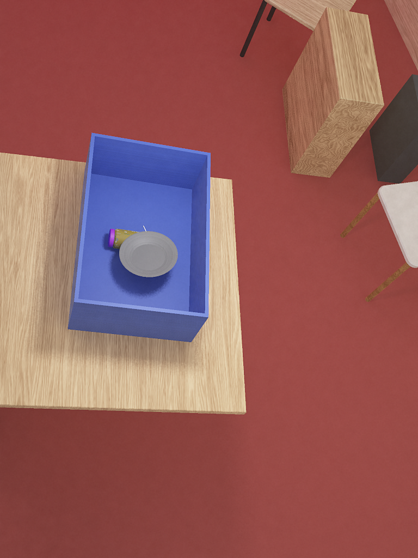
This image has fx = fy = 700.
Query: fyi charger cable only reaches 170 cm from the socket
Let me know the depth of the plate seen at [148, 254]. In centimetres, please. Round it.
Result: 230 cm
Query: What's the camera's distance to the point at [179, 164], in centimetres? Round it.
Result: 241 cm
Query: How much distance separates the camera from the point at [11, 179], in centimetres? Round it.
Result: 238 cm
